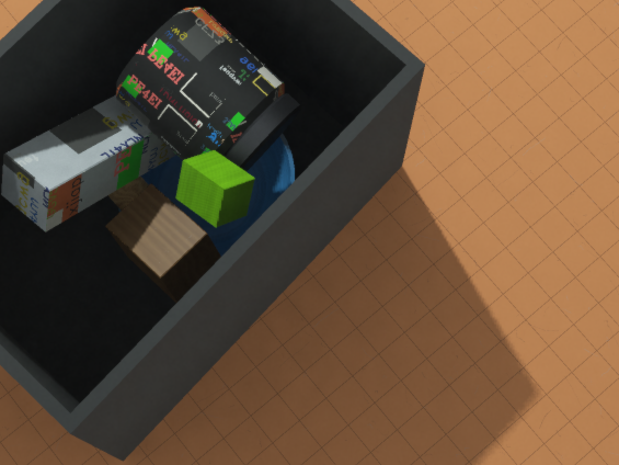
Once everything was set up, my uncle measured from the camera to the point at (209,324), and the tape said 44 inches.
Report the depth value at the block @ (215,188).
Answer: Along the camera's viewing axis, the block @ (215,188) is 42.2 inches out.
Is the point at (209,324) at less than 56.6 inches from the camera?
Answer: Yes
